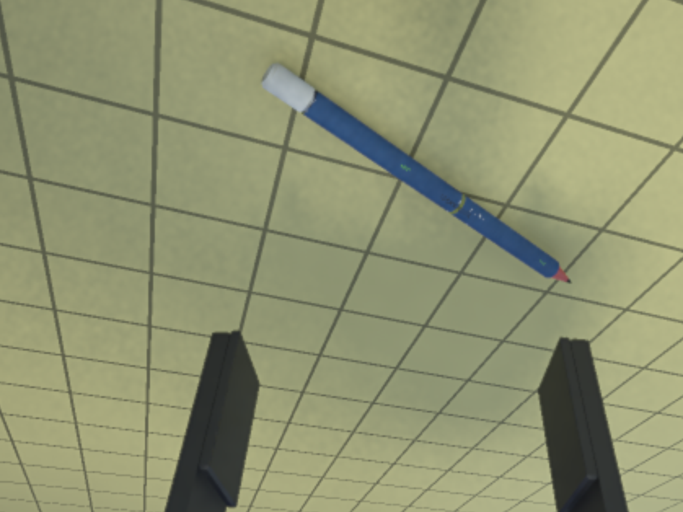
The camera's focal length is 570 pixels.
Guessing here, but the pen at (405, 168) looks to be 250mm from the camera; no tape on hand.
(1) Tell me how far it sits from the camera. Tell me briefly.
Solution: The pen at (405, 168) has a depth from the camera of 168mm.
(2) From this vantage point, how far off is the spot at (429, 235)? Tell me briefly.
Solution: In camera coordinates, the spot at (429, 235) has a depth of 199mm.
